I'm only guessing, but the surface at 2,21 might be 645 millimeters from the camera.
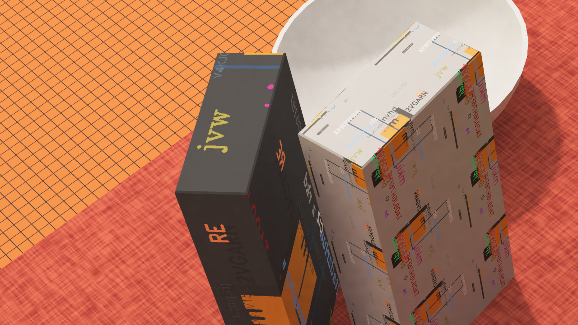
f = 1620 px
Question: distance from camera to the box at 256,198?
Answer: 739 millimeters

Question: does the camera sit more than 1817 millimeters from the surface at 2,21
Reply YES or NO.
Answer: YES

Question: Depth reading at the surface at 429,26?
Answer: 992 millimeters

